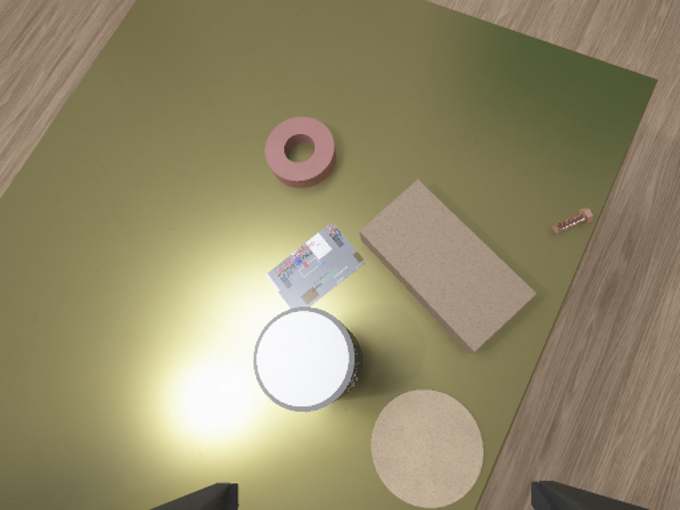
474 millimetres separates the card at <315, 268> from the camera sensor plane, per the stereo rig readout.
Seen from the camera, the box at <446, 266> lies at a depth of 425 millimetres.
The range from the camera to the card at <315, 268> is 474 millimetres.
